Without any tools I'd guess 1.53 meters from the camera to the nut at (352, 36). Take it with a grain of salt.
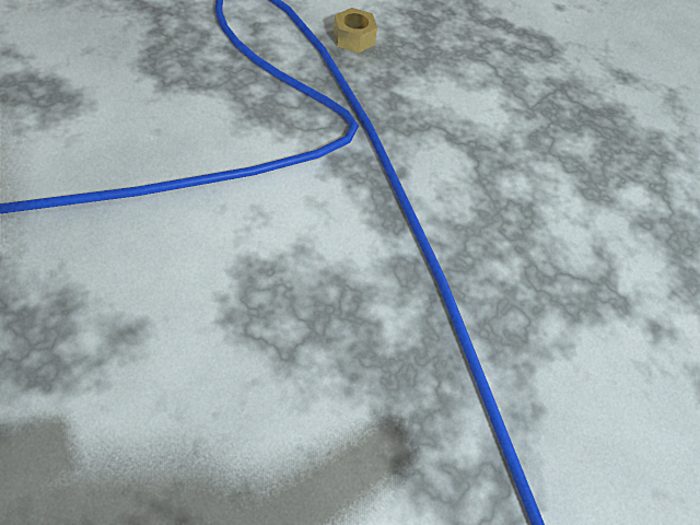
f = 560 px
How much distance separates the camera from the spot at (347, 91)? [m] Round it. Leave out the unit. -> 0.25
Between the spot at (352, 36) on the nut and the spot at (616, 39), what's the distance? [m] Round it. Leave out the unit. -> 0.15
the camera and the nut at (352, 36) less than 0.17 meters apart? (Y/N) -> N
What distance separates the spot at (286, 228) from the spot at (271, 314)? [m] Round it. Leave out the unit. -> 0.04
